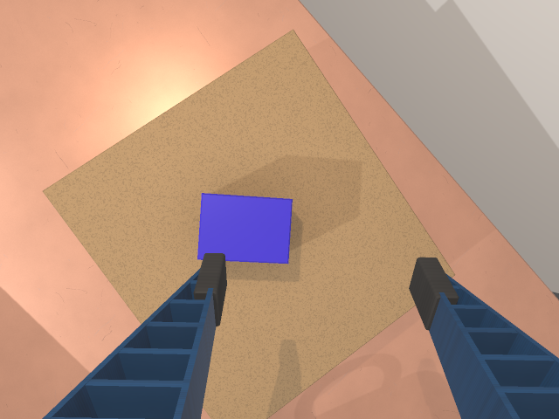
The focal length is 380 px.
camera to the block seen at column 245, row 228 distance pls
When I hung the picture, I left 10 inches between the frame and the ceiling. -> Estimated at 9.3 inches.
